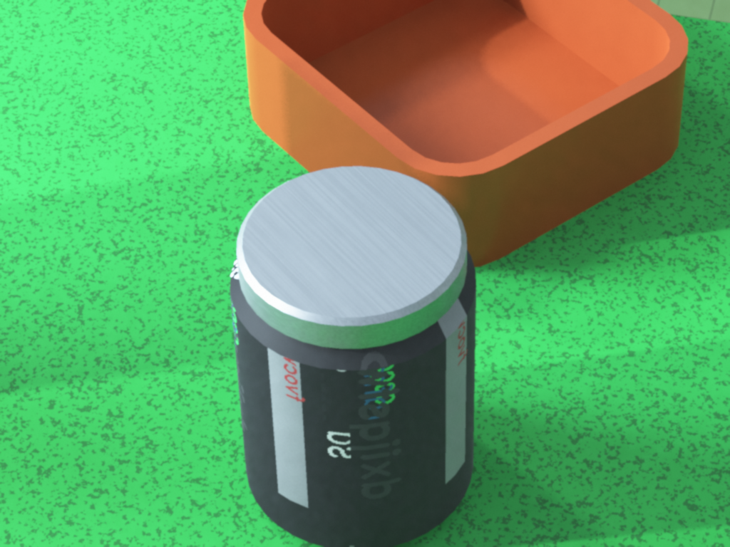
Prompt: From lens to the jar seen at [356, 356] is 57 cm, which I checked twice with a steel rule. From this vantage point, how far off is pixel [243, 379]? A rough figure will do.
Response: 60 cm from the camera.

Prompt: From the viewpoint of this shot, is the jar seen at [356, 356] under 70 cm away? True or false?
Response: True

